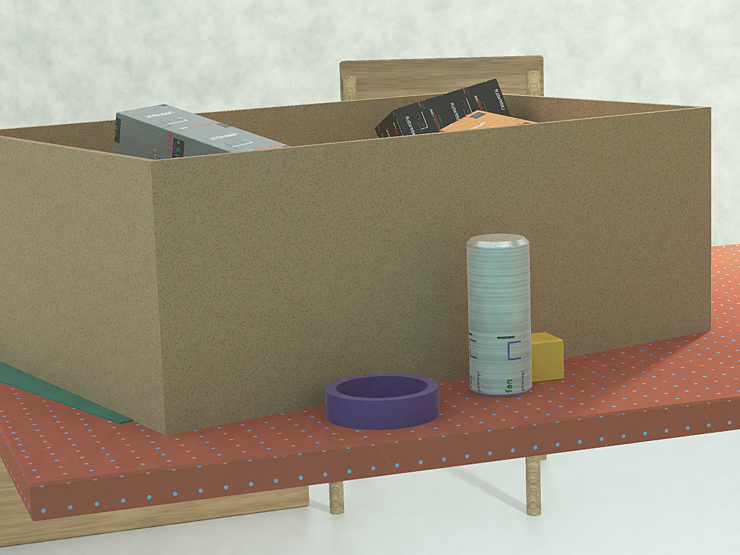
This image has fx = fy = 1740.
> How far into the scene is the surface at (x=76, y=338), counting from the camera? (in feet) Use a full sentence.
In camera coordinates, the surface at (x=76, y=338) has a depth of 5 ft.
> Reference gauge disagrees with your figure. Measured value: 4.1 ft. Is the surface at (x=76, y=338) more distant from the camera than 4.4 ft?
No
